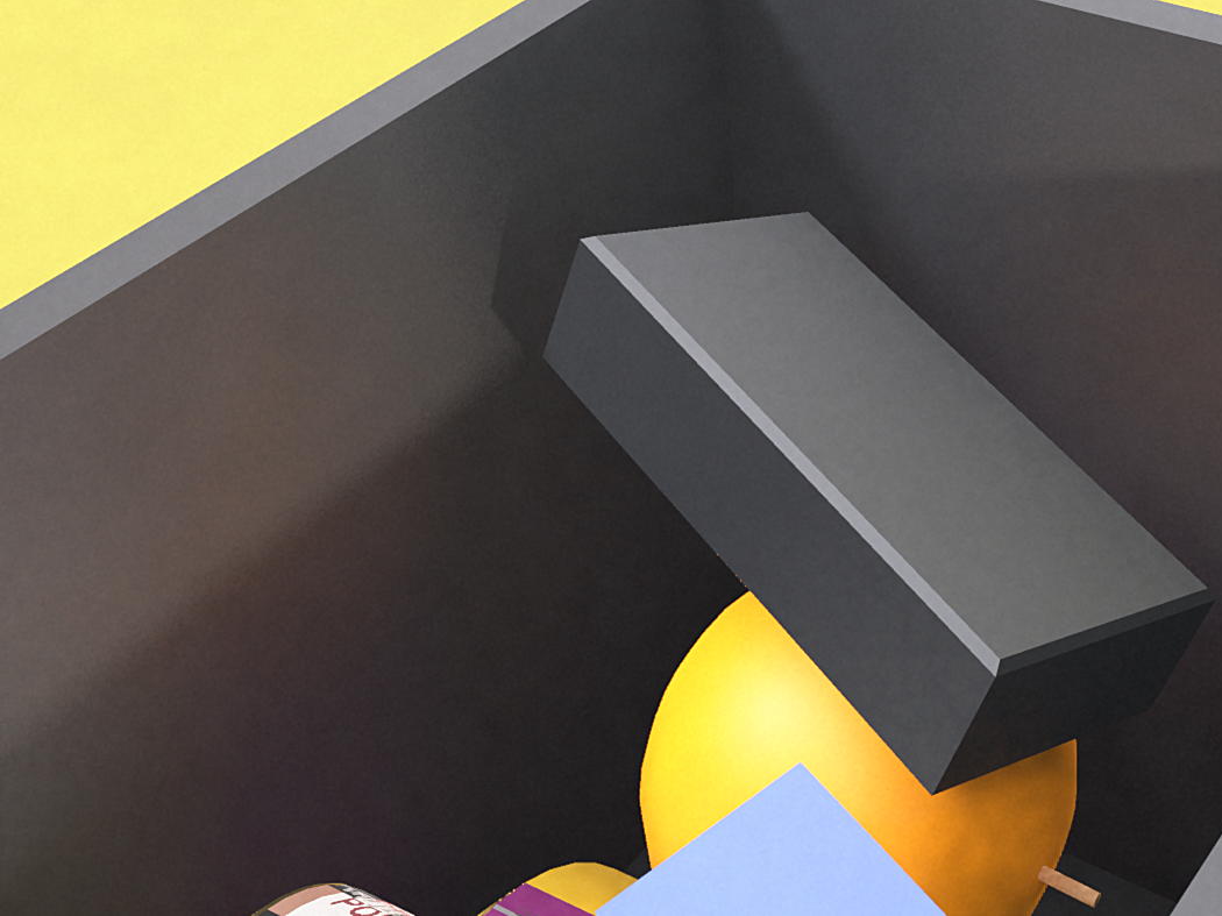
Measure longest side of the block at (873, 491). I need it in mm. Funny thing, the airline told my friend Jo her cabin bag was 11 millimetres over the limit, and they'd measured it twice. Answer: 113 millimetres
